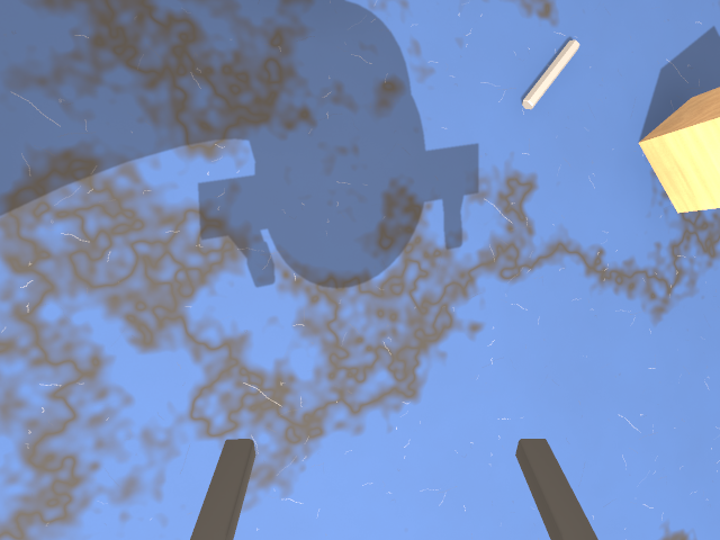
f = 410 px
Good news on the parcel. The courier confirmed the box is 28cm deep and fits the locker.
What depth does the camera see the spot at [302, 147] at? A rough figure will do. roughly 22cm
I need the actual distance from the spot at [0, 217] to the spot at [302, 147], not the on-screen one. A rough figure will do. roughly 14cm
